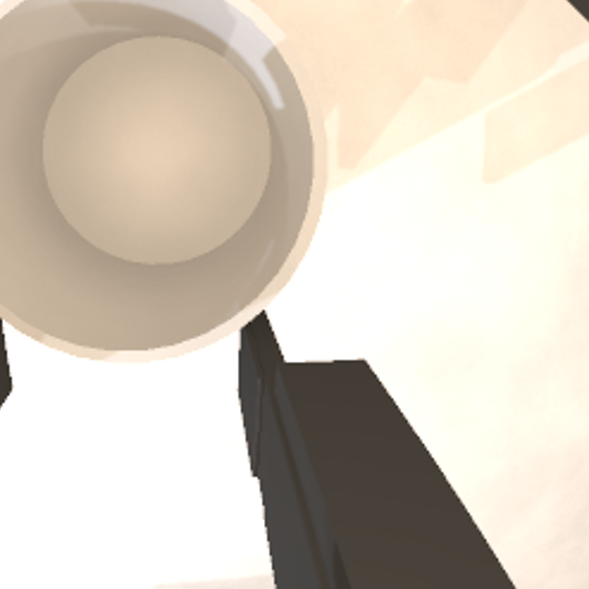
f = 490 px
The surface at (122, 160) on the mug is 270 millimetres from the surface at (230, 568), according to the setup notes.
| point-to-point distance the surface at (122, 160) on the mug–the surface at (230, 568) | 270 millimetres |
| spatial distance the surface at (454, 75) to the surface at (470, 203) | 65 millimetres |
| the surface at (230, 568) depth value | 301 millimetres |
